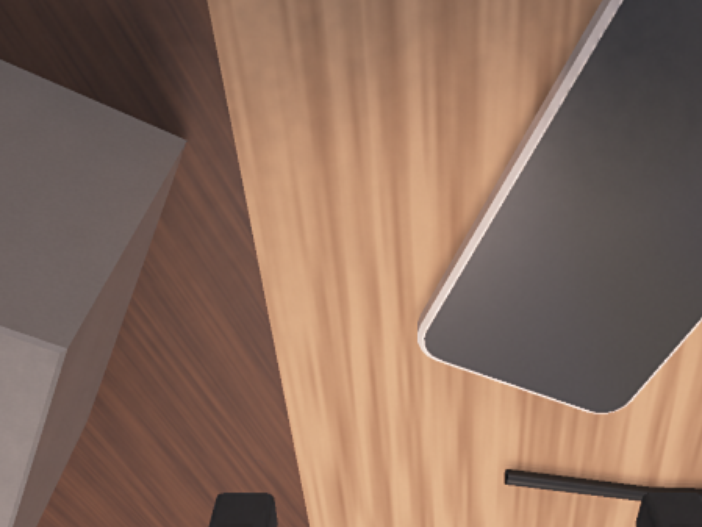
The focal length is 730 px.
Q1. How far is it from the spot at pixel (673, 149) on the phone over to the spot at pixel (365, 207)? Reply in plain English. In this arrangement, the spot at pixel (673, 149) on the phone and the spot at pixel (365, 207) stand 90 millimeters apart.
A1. The Euclidean distance from the spot at pixel (673, 149) on the phone to the spot at pixel (365, 207) measures 90 millimeters.

